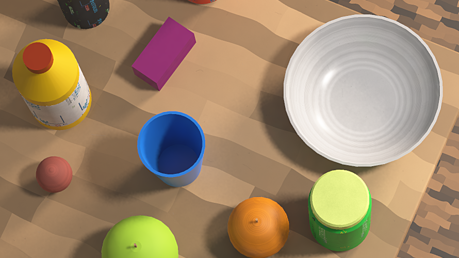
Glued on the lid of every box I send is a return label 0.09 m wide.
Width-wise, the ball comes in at 0.04 m.
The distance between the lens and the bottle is 1.88 m.
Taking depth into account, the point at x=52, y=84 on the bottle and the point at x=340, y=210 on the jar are 0.33 m apart.
